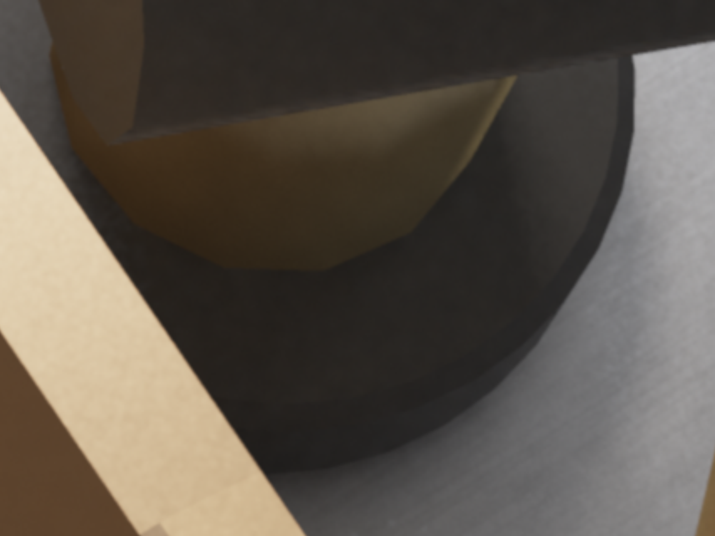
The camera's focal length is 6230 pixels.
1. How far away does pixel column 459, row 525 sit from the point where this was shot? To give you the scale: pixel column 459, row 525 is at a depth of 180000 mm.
I think there's been a mix-up: it looks like 1125 mm, not 180000 mm.
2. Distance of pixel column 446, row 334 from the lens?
approximately 1099 mm
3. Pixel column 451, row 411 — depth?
approximately 1117 mm
